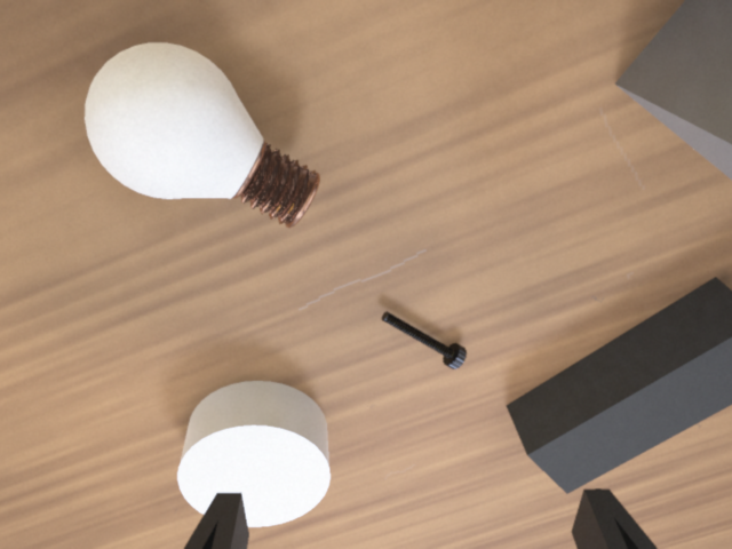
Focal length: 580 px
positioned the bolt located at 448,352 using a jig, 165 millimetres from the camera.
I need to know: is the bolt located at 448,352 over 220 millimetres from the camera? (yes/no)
No
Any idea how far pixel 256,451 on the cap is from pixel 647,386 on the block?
108 millimetres
